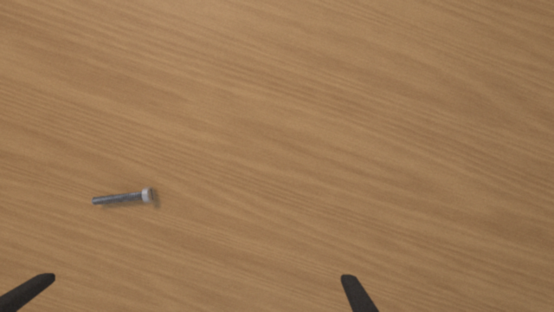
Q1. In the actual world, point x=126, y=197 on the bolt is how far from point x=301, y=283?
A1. roughly 13.9 centimetres

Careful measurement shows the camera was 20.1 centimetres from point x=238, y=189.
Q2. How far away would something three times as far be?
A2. 60.3 centimetres

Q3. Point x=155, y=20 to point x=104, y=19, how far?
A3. roughly 3.4 centimetres

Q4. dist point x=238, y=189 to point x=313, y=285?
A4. roughly 9.1 centimetres

